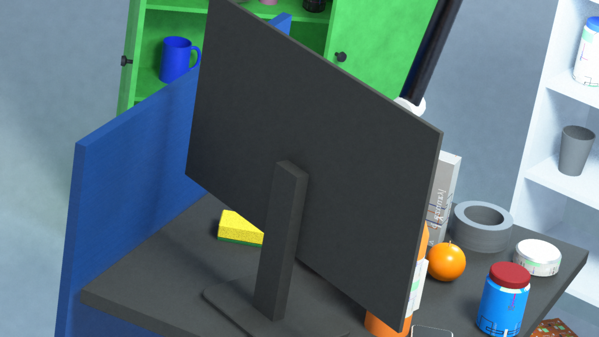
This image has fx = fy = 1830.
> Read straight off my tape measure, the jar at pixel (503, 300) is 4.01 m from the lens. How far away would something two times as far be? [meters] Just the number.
8.02
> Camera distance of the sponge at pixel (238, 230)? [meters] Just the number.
4.24
